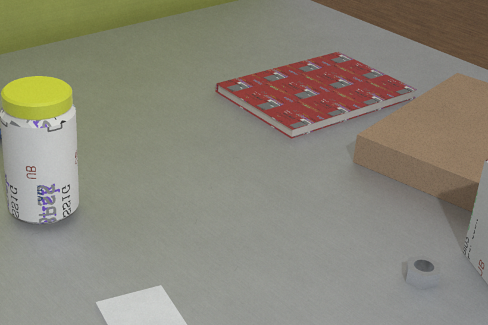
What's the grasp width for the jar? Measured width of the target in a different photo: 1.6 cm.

approximately 6.1 cm

